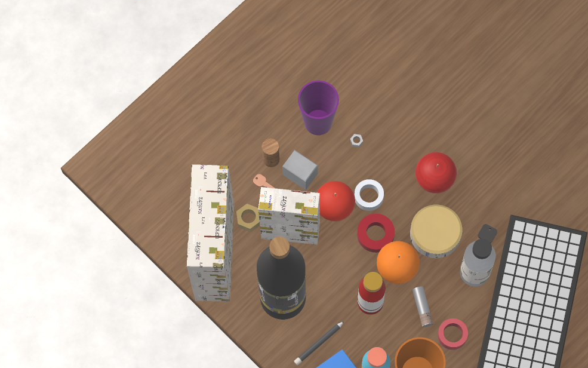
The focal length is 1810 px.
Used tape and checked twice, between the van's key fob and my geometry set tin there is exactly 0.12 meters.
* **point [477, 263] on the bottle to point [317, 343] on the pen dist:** 0.3 meters
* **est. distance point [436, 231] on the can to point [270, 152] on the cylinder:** 0.3 meters
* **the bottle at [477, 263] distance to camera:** 2.89 meters
